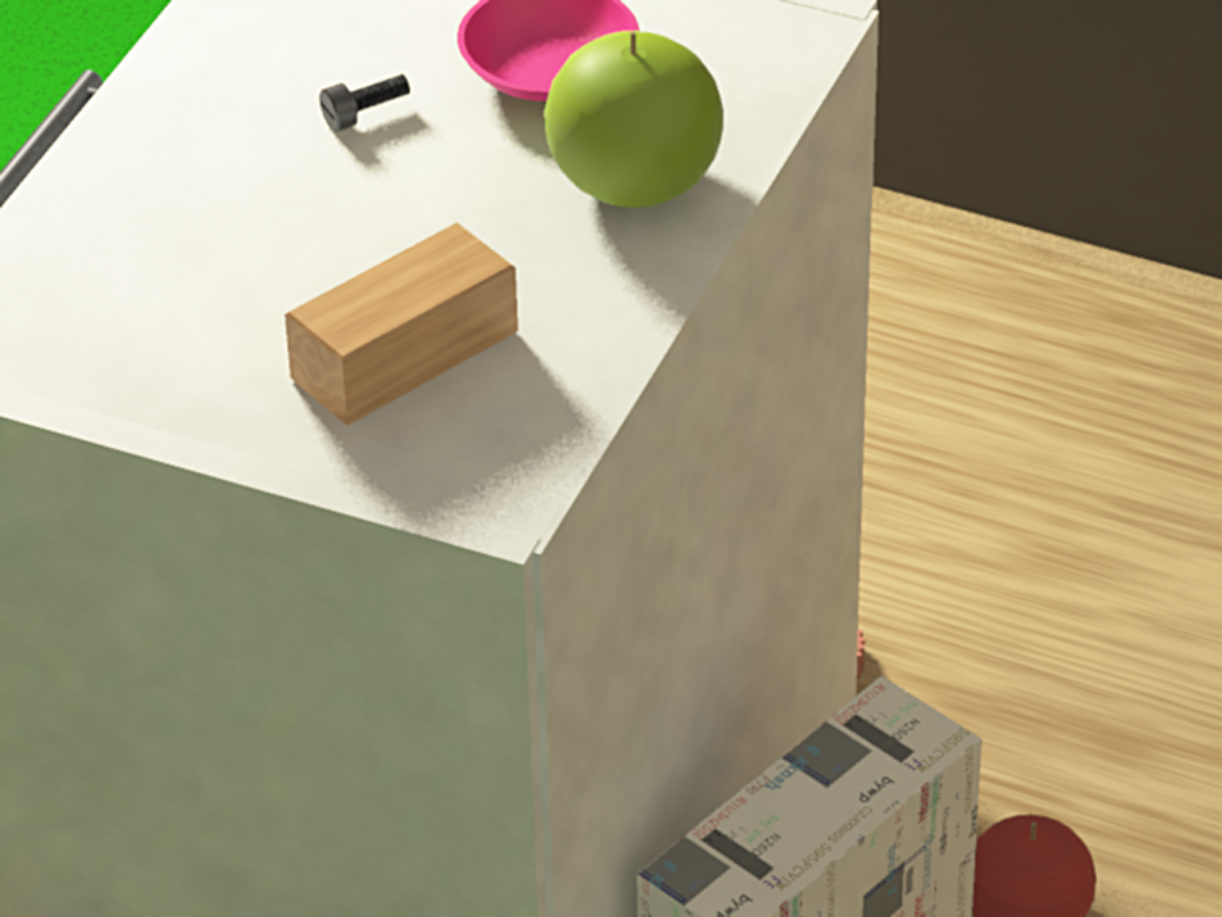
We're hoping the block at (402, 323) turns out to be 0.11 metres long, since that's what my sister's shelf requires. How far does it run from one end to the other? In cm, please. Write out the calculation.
Distance from the camera ≈ 166.0 cm
Opposite edges: (294, 381), (510, 263)
Apparent size = √((510 − 294)² + (381 − 263)²) = 246 px
Focal length ≈ 4270 px
True size = distance from the camera × apparent size ÷ focal length = 166.0 × 246 ÷ 4270 = 9.6 cm
